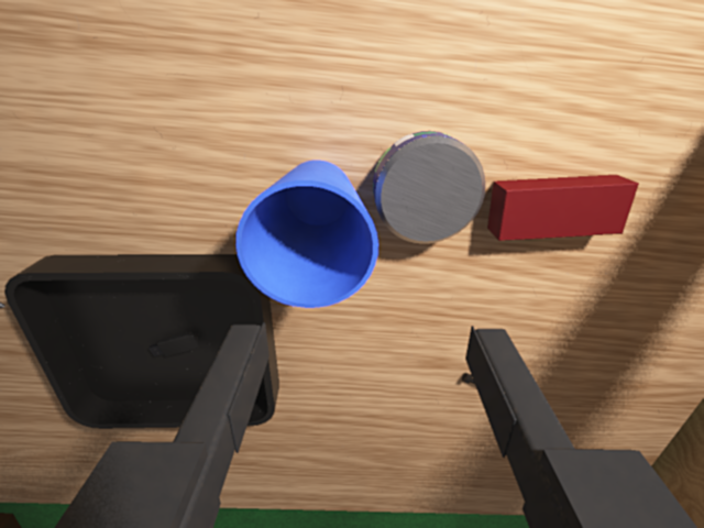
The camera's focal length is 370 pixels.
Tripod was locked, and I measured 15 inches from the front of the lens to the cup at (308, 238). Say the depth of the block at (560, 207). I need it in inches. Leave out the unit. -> 14.6
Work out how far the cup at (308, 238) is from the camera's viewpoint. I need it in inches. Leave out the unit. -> 15
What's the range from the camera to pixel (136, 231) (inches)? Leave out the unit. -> 16.1
